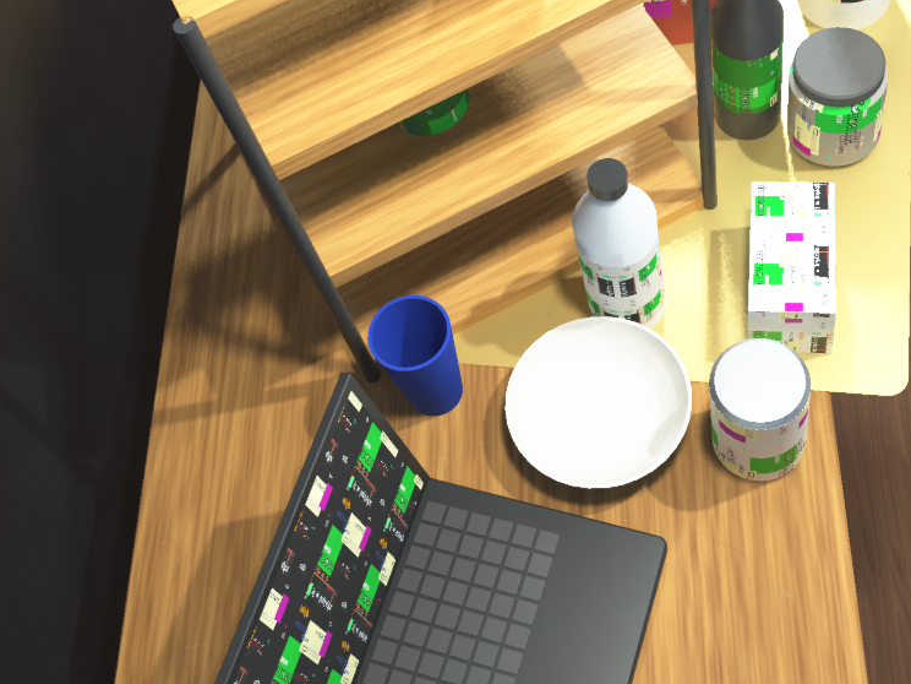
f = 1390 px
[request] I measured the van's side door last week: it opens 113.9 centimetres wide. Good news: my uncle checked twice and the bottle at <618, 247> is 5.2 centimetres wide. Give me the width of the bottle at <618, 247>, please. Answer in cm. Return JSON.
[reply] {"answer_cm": 5.2}
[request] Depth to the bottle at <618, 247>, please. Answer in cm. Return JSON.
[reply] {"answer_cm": 89.5}
